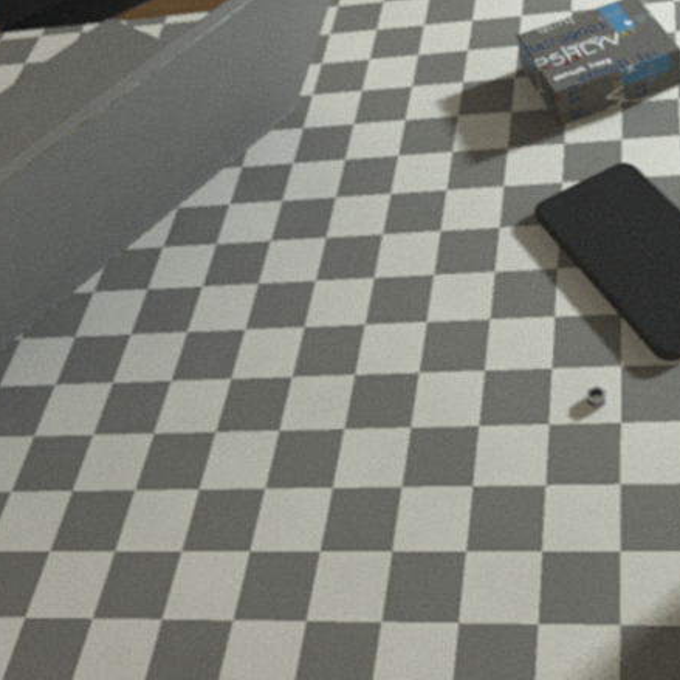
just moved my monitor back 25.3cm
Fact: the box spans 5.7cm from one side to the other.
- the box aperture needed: 5.7cm.
